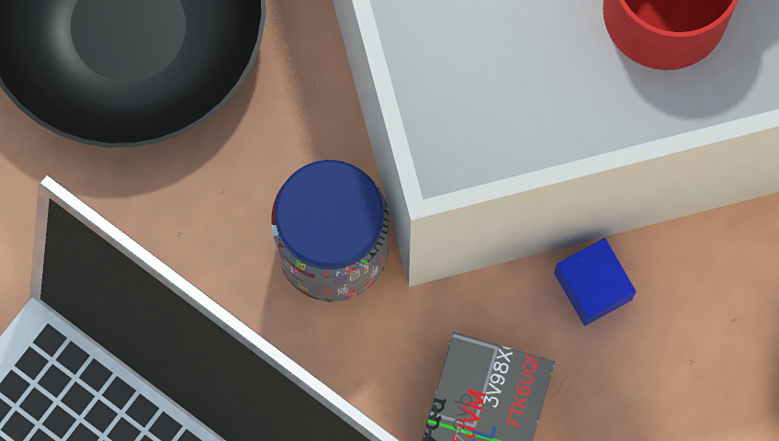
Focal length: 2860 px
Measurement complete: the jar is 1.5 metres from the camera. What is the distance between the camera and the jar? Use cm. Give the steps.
Depth = 150.0 cm (your figure)
Answer: 150.0 cm
